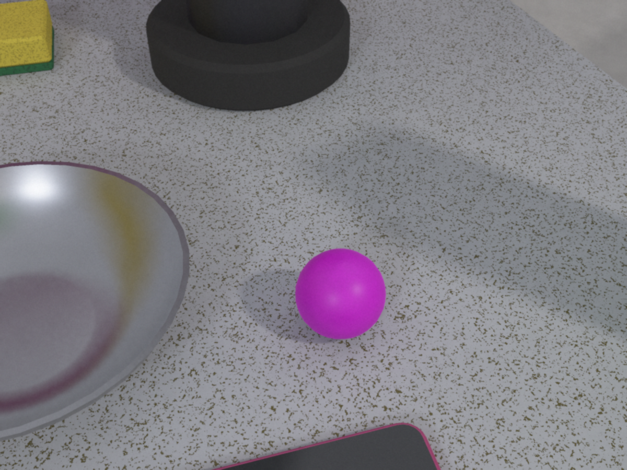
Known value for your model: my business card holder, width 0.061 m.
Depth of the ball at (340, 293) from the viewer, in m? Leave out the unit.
0.343
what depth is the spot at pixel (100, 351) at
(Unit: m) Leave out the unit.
0.361
